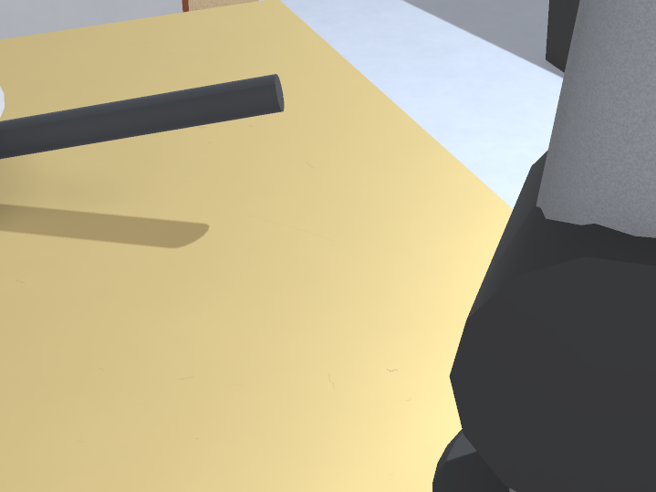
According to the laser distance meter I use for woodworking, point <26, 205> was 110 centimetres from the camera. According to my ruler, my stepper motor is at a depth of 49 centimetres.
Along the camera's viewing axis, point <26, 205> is 110 centimetres out.
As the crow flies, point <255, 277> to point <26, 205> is 22 centimetres.
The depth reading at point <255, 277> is 100 centimetres.
